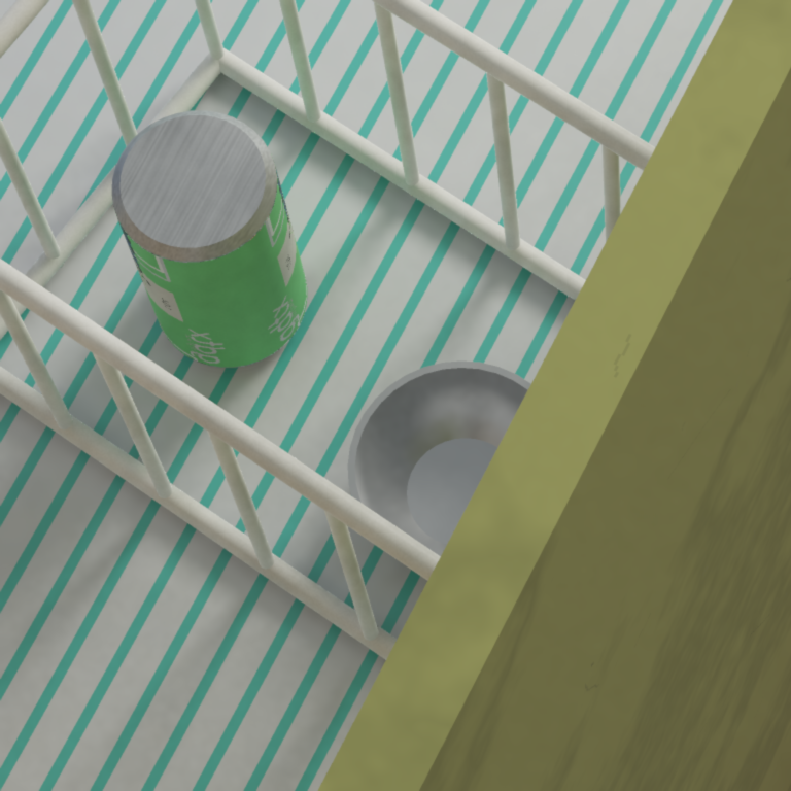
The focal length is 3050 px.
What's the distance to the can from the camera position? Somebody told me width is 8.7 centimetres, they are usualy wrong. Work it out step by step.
Physical size ≈ 6.4 cm
Opposite edges: (136, 264), (287, 214)
Apparent size = √((287 - 136)² + (264 - 214)²) = 159 px
Distance from the camera = focal length × physical size / apparent size = 3050 × 6.4 / 159 = 122.8 cm
